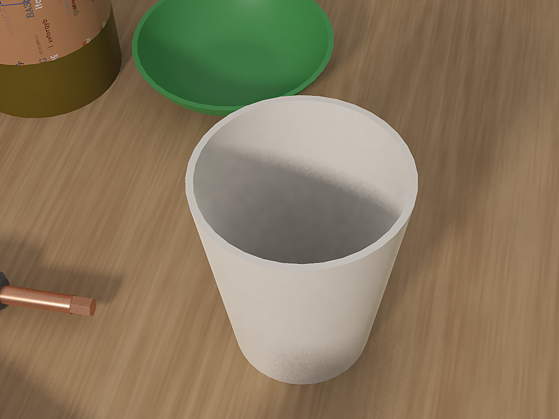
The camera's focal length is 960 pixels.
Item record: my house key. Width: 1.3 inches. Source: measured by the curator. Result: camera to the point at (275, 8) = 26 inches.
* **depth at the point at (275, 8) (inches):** 26
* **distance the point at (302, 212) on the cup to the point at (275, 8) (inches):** 8
